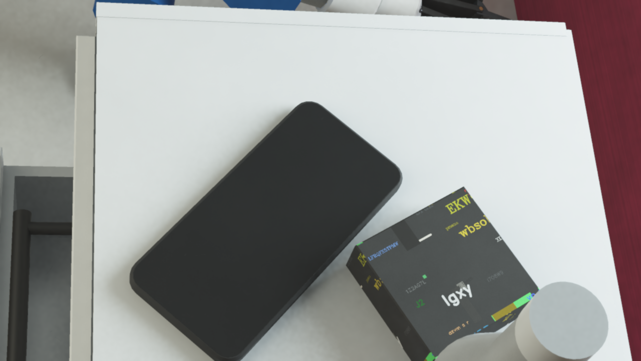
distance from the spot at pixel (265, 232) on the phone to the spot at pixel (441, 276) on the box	3.9 inches
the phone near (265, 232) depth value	28.1 inches
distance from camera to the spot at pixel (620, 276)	55.5 inches
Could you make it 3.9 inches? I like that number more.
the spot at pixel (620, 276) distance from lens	55.5 inches
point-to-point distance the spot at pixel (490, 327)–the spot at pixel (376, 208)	3.7 inches
